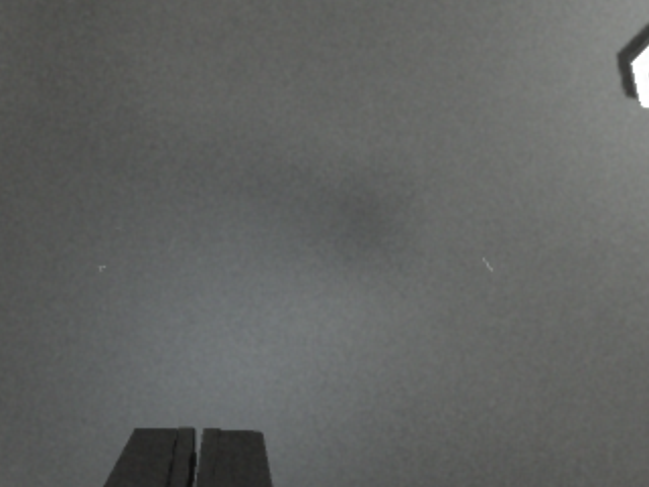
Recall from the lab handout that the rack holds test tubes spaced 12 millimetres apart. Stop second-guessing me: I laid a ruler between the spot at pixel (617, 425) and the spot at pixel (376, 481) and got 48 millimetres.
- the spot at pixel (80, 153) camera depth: 183 millimetres
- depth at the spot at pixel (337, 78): 172 millimetres
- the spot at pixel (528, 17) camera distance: 164 millimetres
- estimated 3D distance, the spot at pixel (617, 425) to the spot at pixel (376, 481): 48 millimetres
